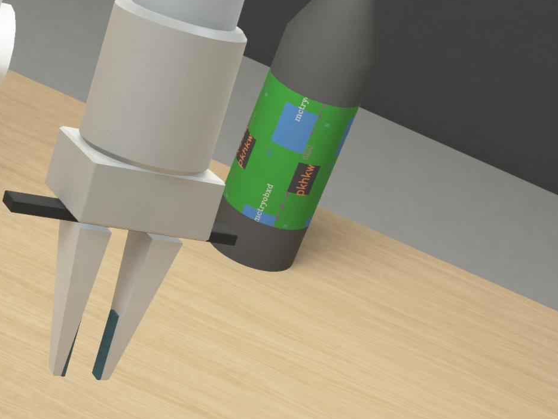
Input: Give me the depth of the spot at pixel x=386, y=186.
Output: Approximately 132.6 inches.
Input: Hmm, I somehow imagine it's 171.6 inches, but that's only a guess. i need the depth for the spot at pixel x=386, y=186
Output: Approximately 132.6 inches.
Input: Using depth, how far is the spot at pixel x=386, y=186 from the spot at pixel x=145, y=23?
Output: Approximately 108 inches.
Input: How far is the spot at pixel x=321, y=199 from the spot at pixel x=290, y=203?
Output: Approximately 79.3 inches.
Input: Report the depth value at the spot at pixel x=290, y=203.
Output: Approximately 45.3 inches.
